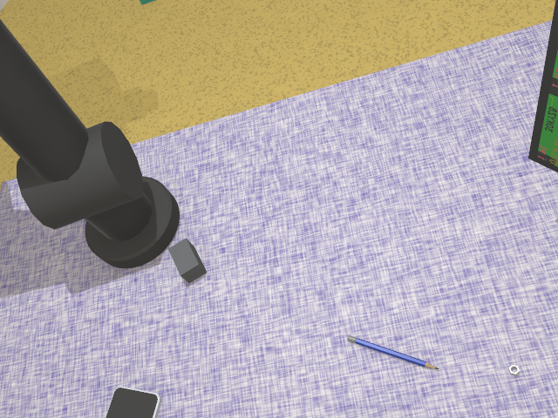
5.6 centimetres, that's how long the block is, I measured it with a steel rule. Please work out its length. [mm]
56 millimeters

